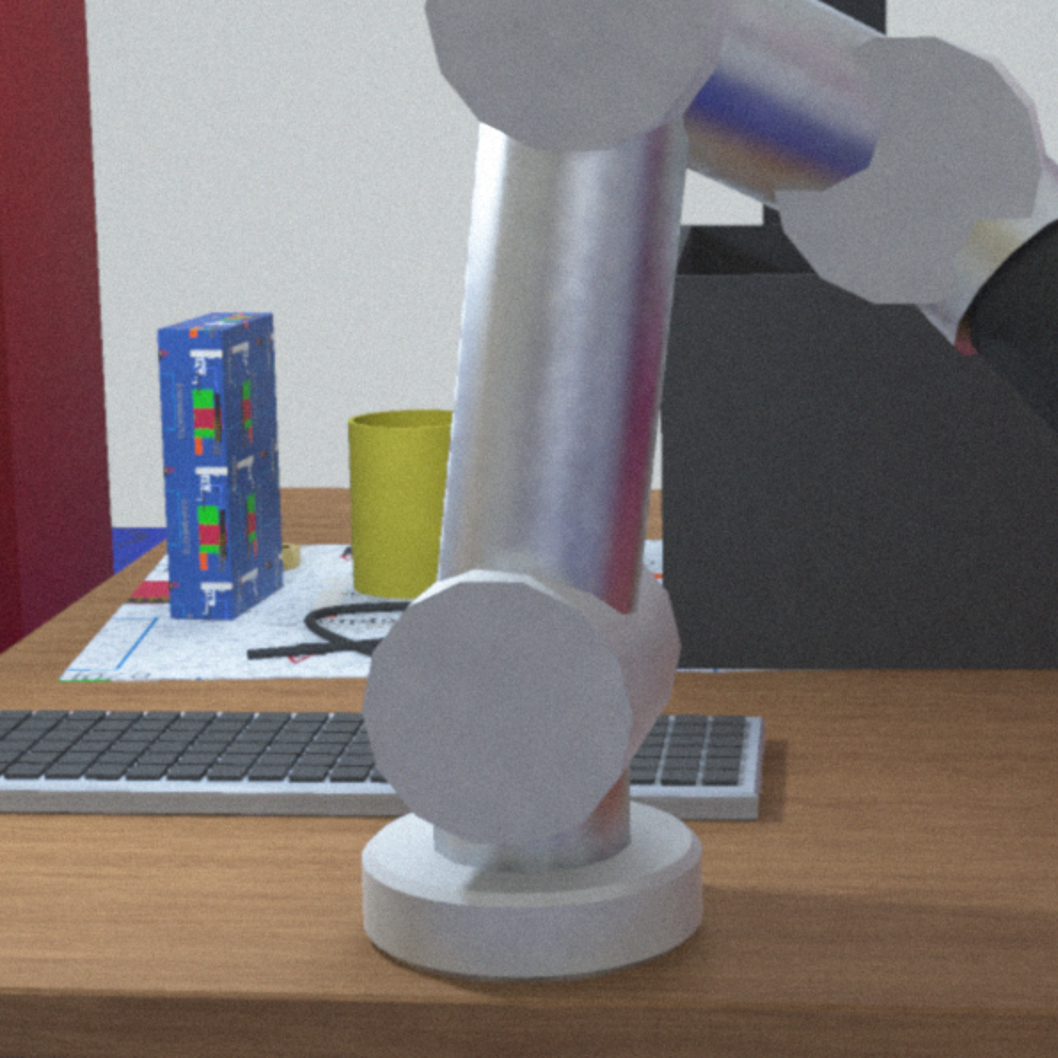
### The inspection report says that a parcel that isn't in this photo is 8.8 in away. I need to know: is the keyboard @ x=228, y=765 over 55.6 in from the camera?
No

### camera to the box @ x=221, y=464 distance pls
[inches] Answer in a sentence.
The box @ x=221, y=464 has a depth from the camera of 59 in.

